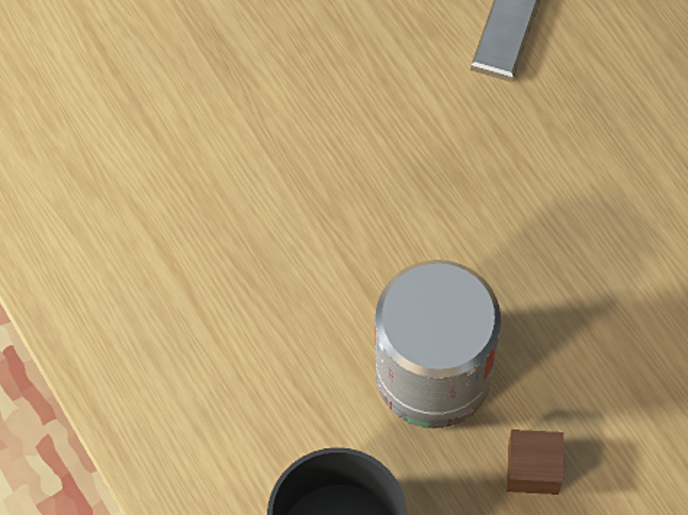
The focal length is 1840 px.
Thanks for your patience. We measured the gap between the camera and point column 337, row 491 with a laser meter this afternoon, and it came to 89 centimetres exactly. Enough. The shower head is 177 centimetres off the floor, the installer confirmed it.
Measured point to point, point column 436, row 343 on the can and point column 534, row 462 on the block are 9 centimetres apart.
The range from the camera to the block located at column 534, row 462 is 87 centimetres.
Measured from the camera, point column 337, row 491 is 89 centimetres away.
